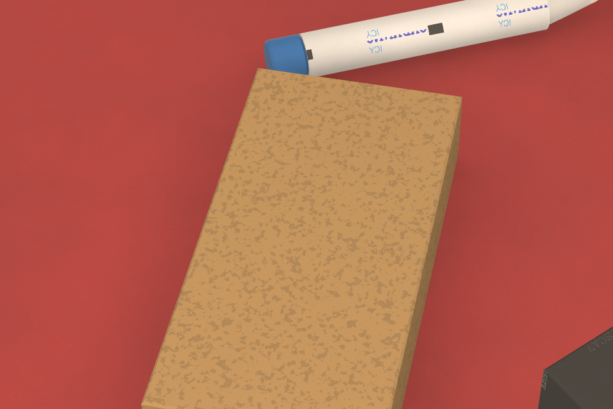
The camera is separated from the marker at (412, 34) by 61.9 cm.
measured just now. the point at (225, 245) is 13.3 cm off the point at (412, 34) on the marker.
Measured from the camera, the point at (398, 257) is 52.5 cm away.
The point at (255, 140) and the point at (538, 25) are 13.3 cm apart.
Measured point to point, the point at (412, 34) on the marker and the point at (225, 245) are 13.3 cm apart.
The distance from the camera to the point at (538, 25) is 62.8 cm.
